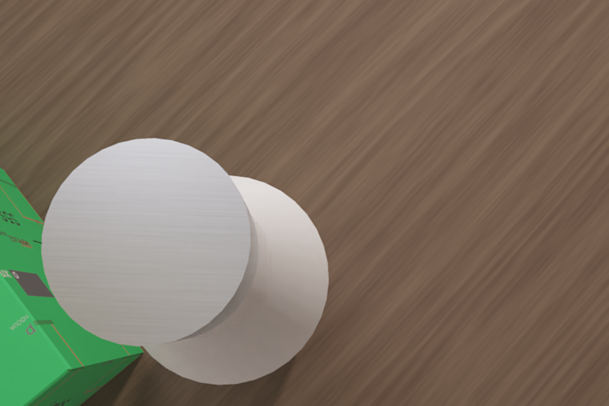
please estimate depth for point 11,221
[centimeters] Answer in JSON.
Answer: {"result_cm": 27.5}
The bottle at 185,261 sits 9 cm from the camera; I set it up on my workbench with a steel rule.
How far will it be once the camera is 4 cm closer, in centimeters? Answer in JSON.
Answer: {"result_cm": 5}
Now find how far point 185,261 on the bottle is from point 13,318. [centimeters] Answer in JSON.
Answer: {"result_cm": 15.4}
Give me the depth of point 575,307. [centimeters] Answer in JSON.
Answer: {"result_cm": 31.7}
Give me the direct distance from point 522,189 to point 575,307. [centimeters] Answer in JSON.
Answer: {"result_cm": 6.5}
